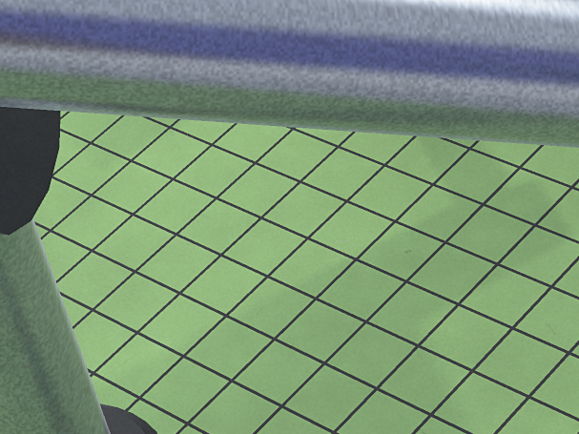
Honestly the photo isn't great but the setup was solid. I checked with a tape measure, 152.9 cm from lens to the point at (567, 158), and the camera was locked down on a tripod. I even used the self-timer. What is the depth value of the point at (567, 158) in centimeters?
I'll go with the given 152.9 centimetres.
